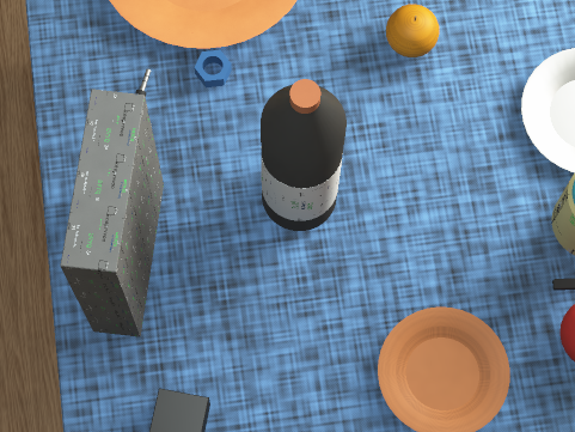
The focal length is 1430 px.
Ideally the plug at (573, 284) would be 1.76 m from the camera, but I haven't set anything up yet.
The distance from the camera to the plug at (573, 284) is 1.64 m.
